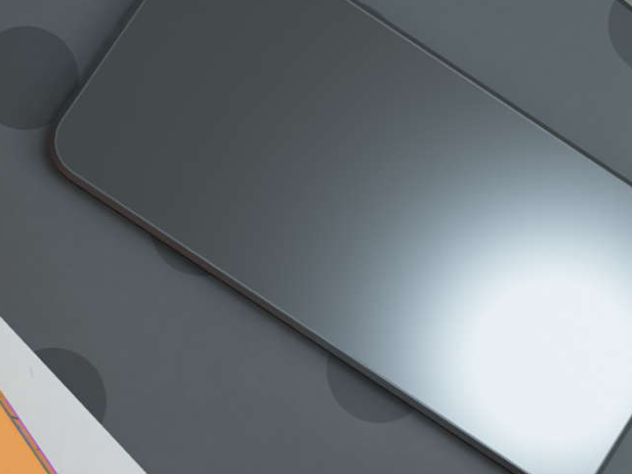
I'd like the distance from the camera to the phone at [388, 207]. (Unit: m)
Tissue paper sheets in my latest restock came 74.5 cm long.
The camera is 0.491 m from the phone at [388, 207].
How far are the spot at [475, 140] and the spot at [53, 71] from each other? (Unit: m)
That's roughly 0.107 m.
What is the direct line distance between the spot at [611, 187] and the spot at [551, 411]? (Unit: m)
Estimated: 0.058 m.
